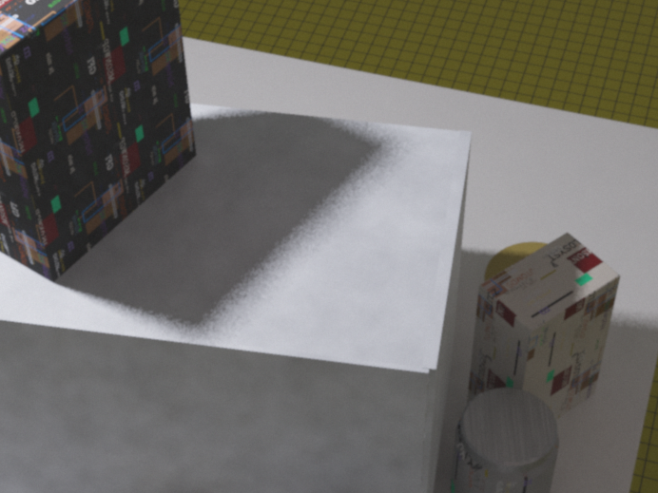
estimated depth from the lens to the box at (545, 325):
43.6 inches.
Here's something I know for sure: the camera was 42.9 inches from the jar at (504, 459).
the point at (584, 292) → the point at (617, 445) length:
6.9 inches.
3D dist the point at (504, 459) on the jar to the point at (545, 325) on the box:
4.4 inches.
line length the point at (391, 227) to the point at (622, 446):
13.9 inches.
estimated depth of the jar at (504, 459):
42.9 inches.
